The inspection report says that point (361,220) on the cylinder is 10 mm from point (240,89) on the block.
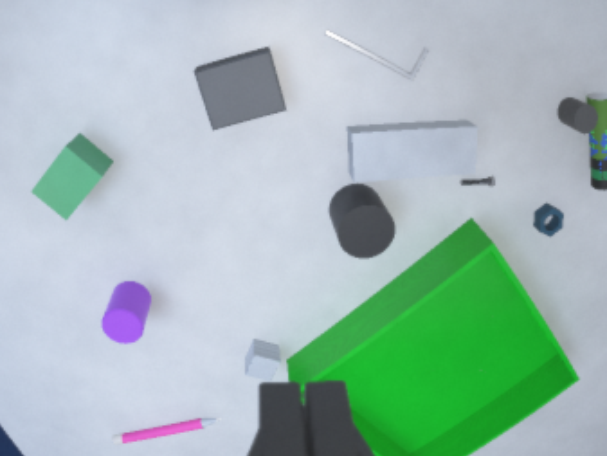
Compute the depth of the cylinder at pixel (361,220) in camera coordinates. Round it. 29 cm.
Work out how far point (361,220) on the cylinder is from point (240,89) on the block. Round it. It looks closer to 10 cm, so I'd double-check that 10 mm.
